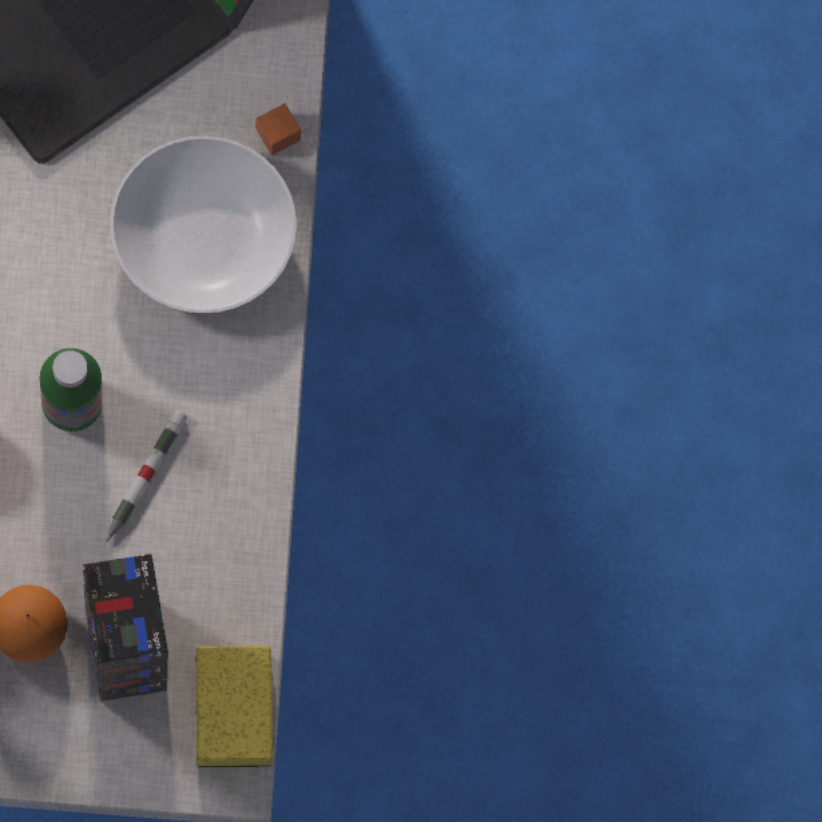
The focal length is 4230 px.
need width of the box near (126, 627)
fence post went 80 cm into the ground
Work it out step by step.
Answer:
Depth ~ 358.5 cm
Edges: (90, 633), (161, 621)
Span in the image = sqrt((161 - 90)**2 + (633 - 621)**2) = 72 px
True span = depth * span in the image / focal length = 358.5 * 72 / 4230 = 6.1 cm
